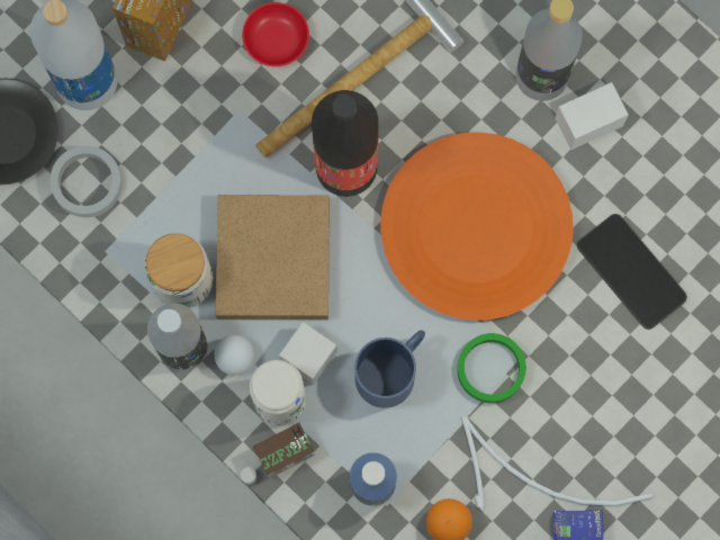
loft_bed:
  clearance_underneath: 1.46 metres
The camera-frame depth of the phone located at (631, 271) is 2.89 metres.
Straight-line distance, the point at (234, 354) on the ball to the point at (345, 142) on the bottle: 0.35 metres.
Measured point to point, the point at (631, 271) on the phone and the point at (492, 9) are 0.43 metres apart.
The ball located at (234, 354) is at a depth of 2.82 metres.
